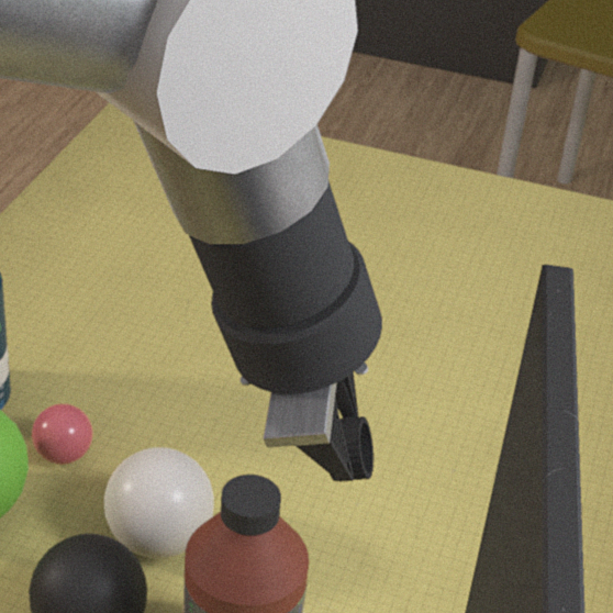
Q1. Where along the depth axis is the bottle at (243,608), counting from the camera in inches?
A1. 25.9 inches

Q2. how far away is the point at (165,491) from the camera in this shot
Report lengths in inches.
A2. 30.3 inches

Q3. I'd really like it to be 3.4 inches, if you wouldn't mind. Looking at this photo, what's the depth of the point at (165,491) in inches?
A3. 30.3 inches

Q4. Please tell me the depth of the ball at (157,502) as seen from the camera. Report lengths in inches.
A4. 30.2 inches

